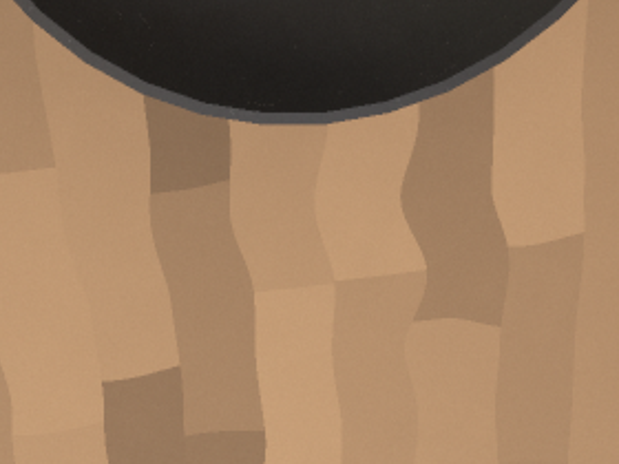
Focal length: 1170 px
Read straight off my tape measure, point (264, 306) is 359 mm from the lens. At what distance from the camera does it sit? 359 mm.
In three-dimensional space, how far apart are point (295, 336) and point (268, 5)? 108 mm.
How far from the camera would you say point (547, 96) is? 344 mm.
